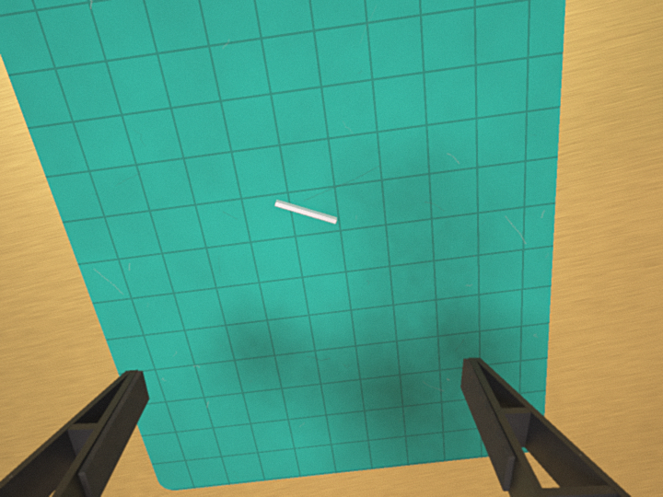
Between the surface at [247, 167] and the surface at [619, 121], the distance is 7.9 inches.
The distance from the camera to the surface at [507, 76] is 9.2 inches.
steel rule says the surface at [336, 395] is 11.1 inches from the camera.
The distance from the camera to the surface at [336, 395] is 11.1 inches.
